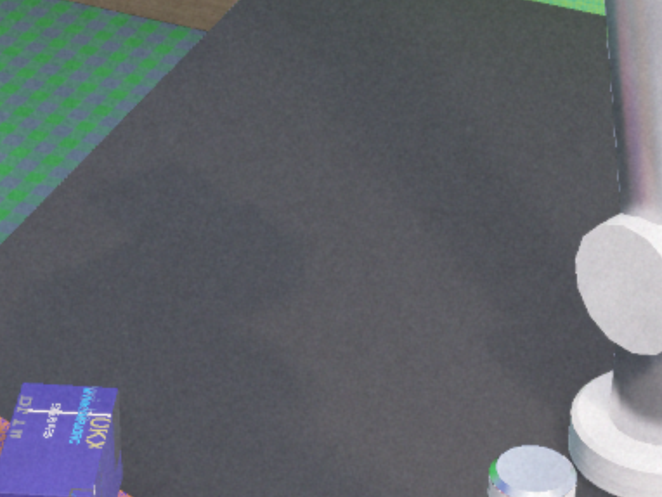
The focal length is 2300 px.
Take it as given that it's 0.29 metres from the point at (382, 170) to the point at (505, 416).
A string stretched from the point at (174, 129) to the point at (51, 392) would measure 0.41 metres.
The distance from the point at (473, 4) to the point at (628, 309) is 0.61 metres.
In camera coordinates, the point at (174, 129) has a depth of 1.67 metres.
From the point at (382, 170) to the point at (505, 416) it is 0.29 metres.
